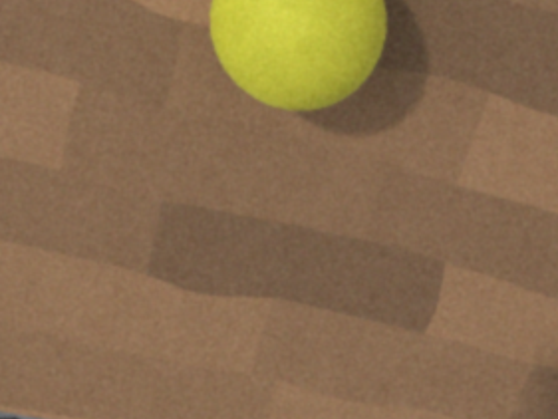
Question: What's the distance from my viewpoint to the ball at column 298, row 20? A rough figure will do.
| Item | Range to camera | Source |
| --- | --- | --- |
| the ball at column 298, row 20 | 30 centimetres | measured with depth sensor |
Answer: Using the given value, 30 centimetres.

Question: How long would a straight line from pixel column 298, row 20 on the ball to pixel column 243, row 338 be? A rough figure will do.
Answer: I get 18 centimetres.

